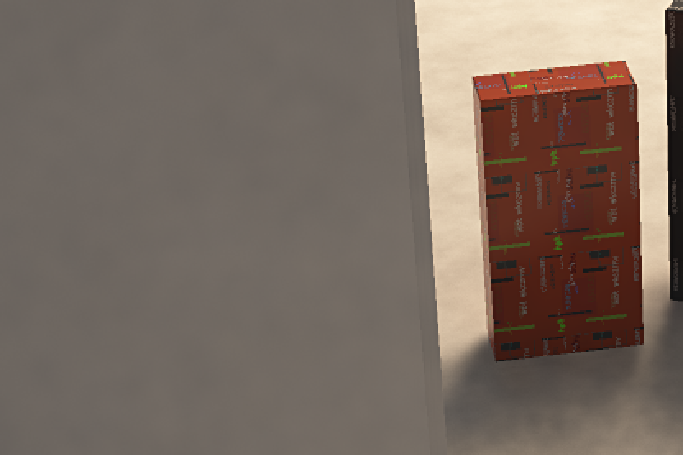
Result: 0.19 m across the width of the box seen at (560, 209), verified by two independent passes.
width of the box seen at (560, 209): 0.19 m
